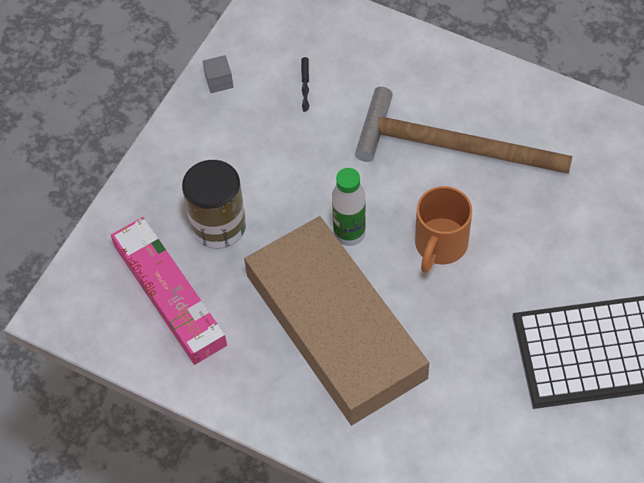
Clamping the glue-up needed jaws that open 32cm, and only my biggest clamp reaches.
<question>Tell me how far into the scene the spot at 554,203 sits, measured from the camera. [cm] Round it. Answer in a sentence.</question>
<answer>Along the camera's viewing axis, the spot at 554,203 is 188cm out.</answer>
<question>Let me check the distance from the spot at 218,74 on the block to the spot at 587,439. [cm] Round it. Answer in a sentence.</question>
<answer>Between the spot at 218,74 on the block and the spot at 587,439, the distance is 72cm.</answer>
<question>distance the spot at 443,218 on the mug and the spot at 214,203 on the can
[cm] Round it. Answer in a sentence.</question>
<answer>The spot at 443,218 on the mug and the spot at 214,203 on the can are 32cm apart.</answer>
